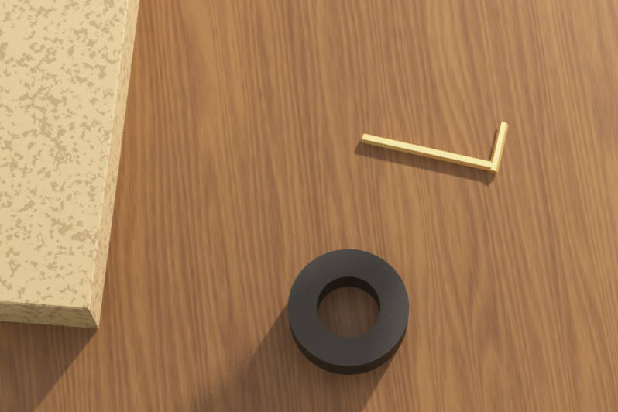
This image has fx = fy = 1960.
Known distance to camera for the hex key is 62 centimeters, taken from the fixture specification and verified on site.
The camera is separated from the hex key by 62 centimeters.
